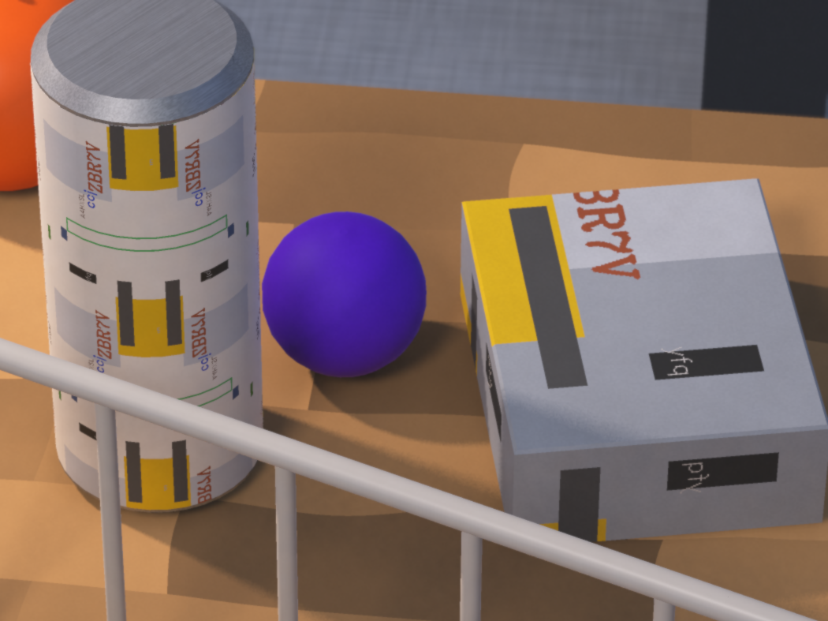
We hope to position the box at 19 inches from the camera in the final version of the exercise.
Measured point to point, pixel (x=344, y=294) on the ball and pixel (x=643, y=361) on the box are 3.1 inches apart.
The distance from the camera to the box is 43.8 inches.
